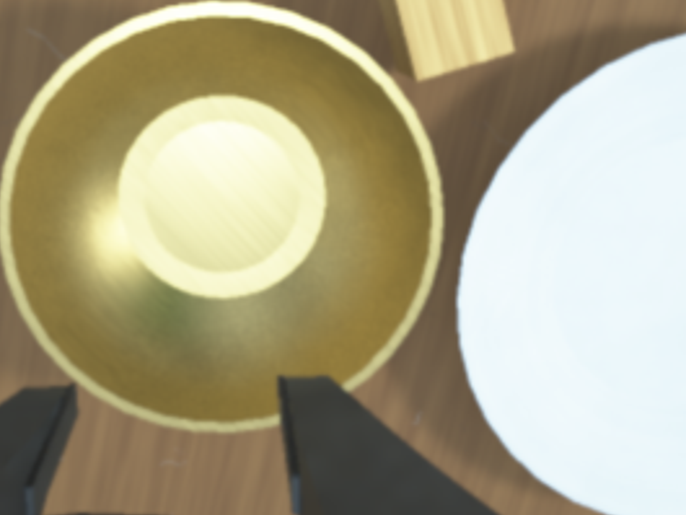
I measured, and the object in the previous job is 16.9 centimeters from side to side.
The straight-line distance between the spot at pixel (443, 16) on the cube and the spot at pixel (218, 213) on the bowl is 9.5 centimeters.
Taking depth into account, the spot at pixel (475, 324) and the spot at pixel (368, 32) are 10.1 centimeters apart.
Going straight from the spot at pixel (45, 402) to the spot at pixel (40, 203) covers 13.8 centimeters.
